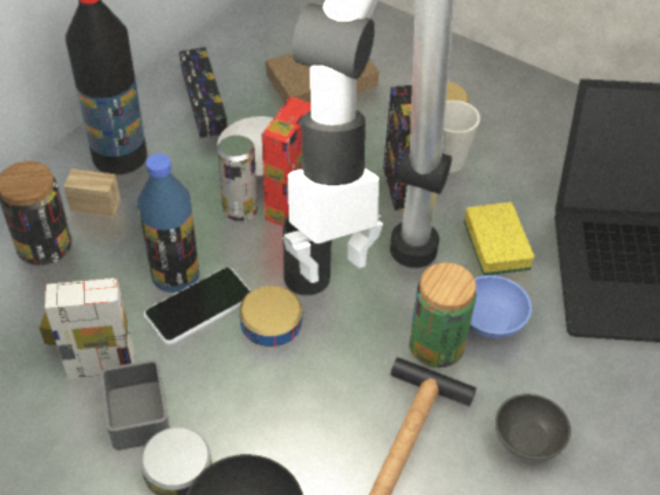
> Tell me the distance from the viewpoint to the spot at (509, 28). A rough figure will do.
171 centimetres
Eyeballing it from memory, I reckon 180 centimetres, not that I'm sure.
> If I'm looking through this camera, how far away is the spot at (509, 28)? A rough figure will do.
171 centimetres
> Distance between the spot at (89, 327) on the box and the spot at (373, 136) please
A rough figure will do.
61 centimetres
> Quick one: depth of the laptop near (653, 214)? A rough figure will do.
148 centimetres
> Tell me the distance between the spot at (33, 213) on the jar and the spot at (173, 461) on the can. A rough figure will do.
40 centimetres
